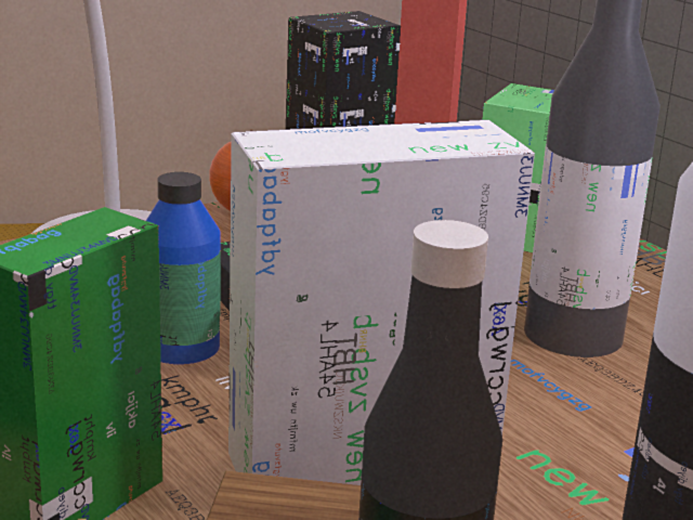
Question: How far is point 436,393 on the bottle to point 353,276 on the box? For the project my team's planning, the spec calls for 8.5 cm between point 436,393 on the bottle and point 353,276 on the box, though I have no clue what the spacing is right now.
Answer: 17.2 cm

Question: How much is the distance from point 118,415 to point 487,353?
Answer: 21.4 cm

